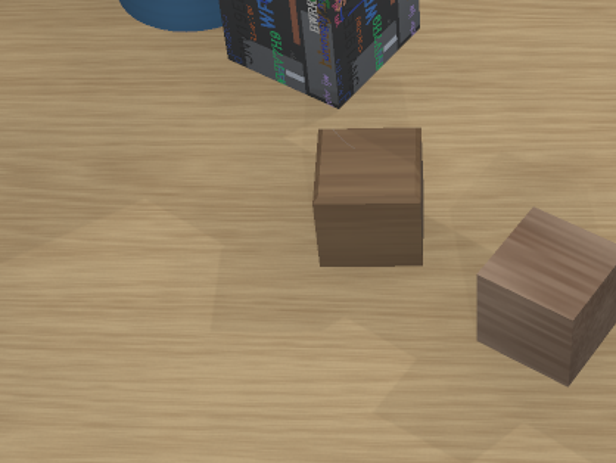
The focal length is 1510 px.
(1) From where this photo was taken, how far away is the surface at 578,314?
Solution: Roughly 368 millimeters.
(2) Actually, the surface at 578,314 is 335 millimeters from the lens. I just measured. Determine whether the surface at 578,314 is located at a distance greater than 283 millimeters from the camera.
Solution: Yes.
